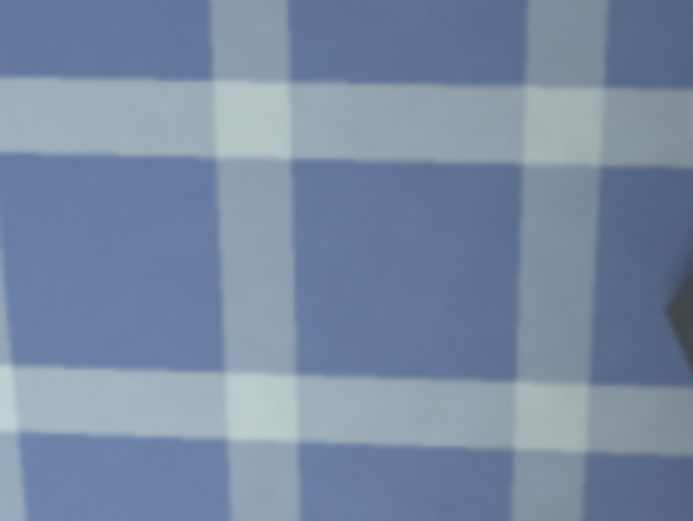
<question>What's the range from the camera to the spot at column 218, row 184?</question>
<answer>About 19.9 cm.</answer>
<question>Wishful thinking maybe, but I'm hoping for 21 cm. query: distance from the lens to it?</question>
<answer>About 19.9 cm.</answer>
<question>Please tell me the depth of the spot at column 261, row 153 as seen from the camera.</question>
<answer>About 19.7 cm.</answer>
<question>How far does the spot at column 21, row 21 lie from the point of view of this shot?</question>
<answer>About 19.6 cm.</answer>
